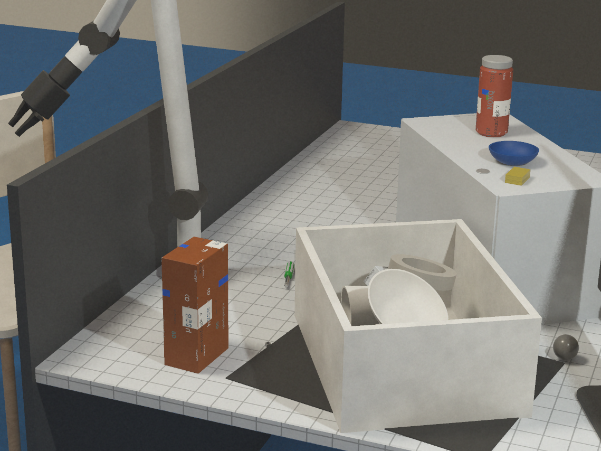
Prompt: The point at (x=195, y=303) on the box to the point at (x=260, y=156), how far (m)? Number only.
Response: 0.91

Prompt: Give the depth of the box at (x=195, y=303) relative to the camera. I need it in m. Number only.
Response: 1.92

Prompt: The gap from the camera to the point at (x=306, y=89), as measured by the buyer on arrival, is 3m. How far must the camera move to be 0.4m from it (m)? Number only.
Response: 2.6

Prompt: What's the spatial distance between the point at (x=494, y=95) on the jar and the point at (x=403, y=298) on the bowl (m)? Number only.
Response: 0.58

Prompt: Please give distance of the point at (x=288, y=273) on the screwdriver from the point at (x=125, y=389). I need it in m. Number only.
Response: 0.49

